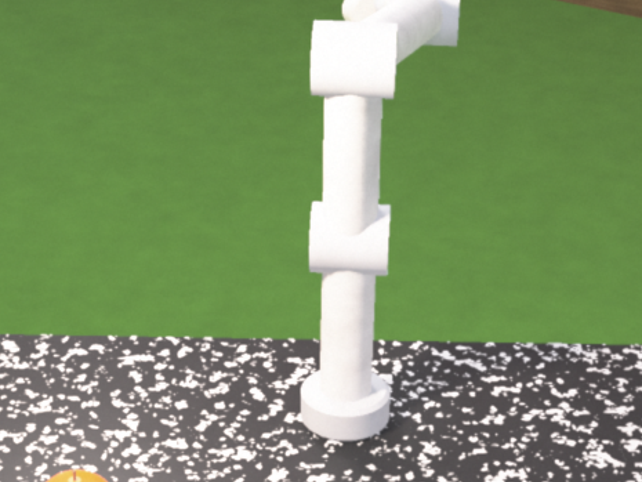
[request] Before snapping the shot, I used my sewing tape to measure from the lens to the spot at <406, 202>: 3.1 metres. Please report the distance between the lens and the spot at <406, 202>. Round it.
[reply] 3.1 metres.
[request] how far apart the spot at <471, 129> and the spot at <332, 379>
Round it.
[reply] 2 metres.
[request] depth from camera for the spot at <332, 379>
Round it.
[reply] 1.4 metres.
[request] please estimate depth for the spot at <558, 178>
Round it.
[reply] 3.2 metres.
